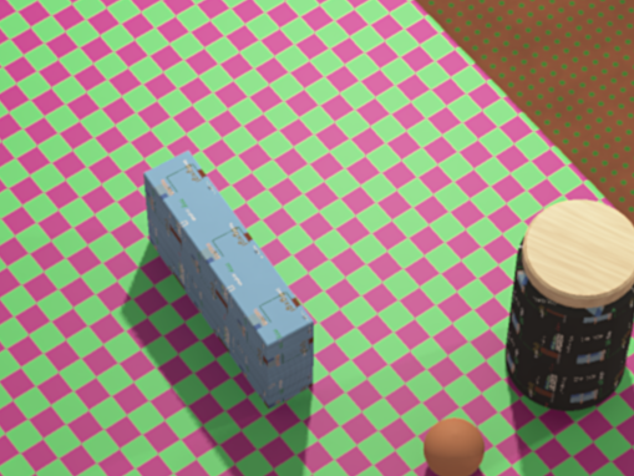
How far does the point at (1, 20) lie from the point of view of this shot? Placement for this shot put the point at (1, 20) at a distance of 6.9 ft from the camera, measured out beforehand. 6.9 ft
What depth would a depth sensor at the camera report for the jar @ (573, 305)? 5.9 ft
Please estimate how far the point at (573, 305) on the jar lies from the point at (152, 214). 1.1 ft
